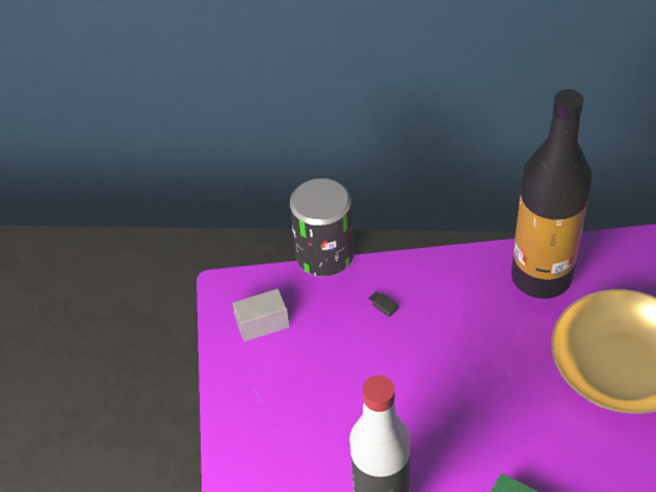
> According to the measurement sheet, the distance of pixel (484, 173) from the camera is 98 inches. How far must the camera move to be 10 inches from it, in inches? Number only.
88
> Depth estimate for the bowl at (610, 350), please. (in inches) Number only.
71.9
